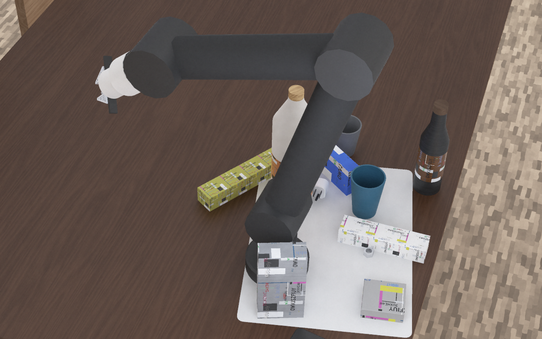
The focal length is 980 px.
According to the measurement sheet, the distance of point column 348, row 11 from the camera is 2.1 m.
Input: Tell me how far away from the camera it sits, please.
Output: 2.1 m.
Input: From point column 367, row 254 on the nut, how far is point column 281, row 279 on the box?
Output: 0.2 m.
